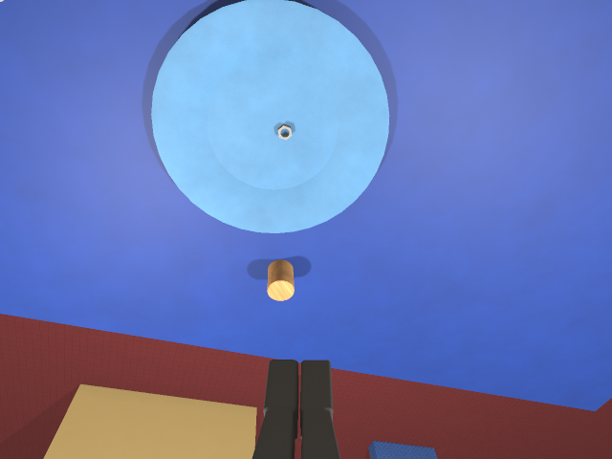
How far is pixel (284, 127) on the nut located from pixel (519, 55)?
23.2 centimeters
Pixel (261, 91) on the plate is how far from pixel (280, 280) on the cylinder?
20.4 centimeters
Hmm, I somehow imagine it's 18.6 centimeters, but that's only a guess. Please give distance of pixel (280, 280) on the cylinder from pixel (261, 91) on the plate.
20.4 centimeters
